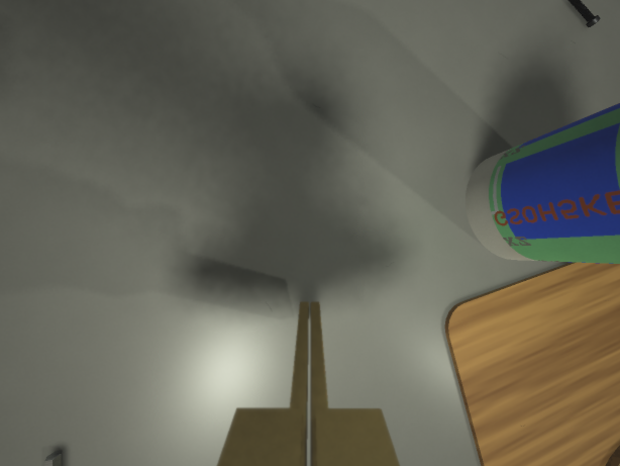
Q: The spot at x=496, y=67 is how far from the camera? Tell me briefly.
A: Looks like 151 mm.
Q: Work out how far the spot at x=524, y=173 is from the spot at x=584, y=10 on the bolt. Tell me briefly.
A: 171 mm
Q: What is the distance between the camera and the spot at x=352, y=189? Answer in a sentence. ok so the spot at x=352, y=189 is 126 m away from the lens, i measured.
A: About 126 mm, going by the photo. Is 126 m a typo?
